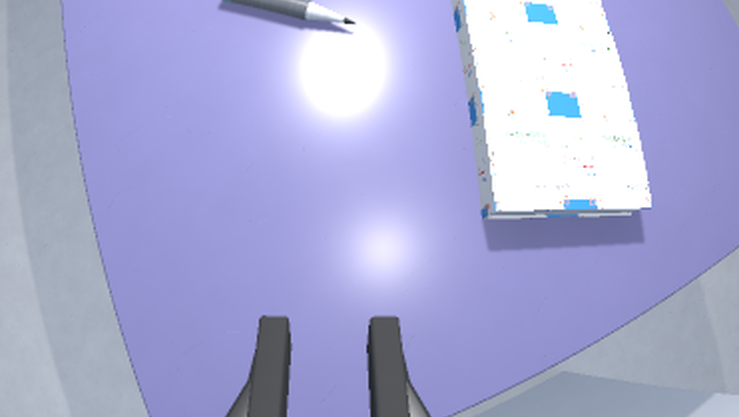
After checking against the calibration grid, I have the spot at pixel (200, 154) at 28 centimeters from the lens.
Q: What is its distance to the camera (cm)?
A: 28 centimeters
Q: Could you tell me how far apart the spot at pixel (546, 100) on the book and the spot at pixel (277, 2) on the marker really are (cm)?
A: approximately 19.1 centimeters
